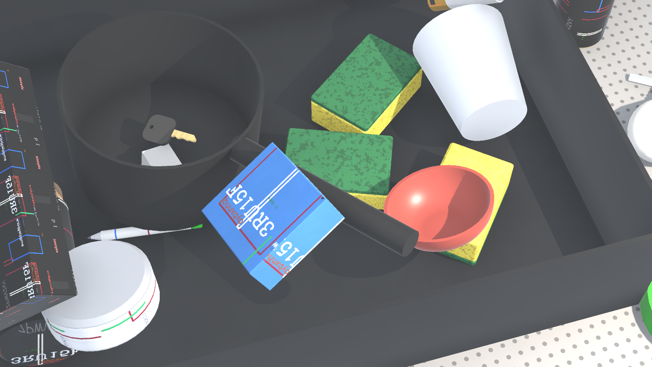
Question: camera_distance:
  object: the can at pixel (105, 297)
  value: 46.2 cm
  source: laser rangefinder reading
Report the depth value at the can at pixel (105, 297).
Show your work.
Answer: Depth ~ 46.2 cm (given)
So the depth is 46.2 cm.
